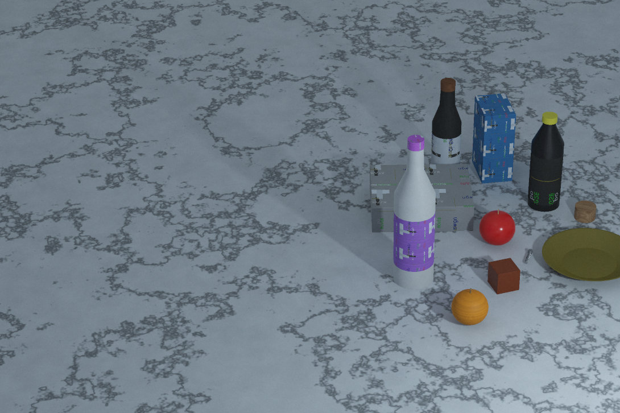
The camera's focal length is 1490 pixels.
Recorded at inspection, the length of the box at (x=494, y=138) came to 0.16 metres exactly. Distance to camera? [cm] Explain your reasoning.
True size = 16.0 cm (given)
Edge pixels: (492, 182), (495, 94)
Size in the image = sqrt((495 - 492)^2 + (182 - 94)^2) = 88 px
Depth = focal length * true size / size in the image = 1490 * 16.0 / 88 = 270.9 cm
